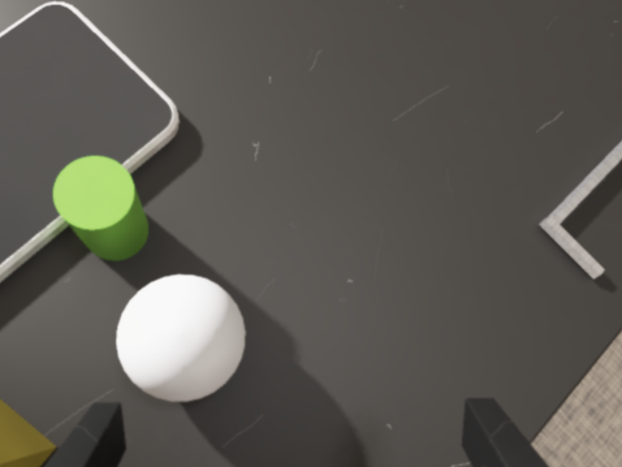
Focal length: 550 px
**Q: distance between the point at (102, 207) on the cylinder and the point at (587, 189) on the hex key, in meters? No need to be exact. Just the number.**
0.19

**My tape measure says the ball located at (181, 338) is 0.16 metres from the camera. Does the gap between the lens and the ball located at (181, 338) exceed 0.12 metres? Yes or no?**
Yes

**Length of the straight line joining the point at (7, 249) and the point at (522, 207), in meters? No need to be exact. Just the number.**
0.2

